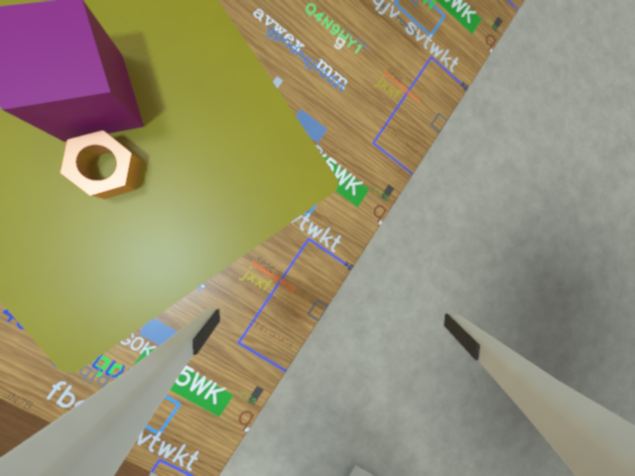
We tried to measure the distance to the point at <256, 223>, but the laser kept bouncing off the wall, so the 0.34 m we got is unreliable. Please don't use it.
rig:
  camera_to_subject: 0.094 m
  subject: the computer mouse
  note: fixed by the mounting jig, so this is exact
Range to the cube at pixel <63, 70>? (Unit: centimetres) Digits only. 16.9
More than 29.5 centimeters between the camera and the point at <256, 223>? No.
